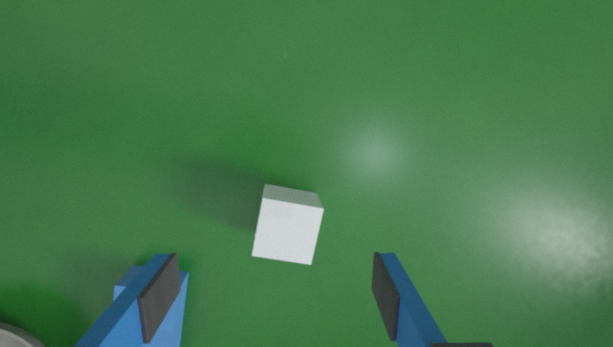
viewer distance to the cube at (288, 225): 22.8 centimetres
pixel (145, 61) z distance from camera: 23.8 centimetres
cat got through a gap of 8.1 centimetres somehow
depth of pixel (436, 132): 26.9 centimetres
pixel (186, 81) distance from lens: 24.3 centimetres
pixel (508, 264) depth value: 30.1 centimetres
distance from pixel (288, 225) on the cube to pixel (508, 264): 22.1 centimetres
